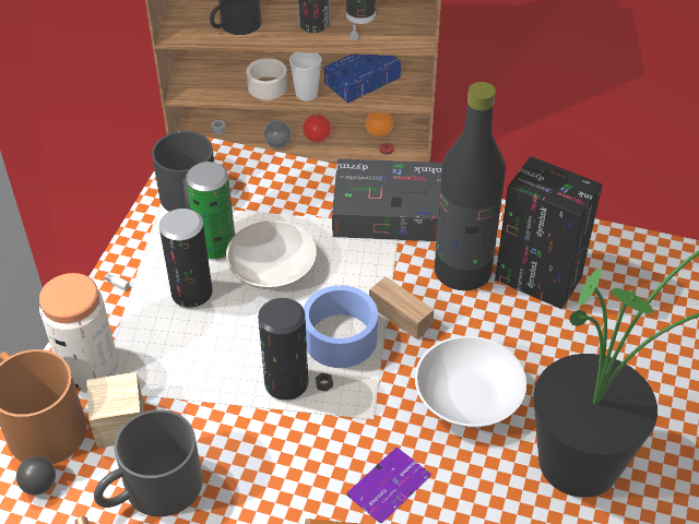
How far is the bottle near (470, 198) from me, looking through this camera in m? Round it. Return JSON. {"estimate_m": 1.4}
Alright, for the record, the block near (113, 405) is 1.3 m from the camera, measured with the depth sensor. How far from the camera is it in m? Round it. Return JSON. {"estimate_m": 1.3}
